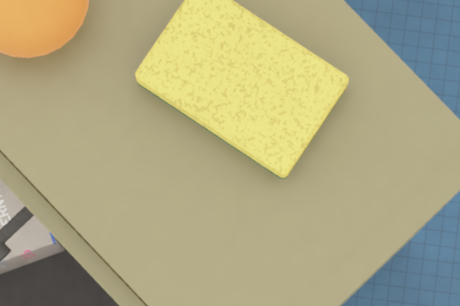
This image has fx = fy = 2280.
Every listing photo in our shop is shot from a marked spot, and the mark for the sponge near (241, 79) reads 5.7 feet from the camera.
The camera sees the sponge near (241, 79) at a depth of 5.7 feet.
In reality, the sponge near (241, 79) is 0.3 feet wide.
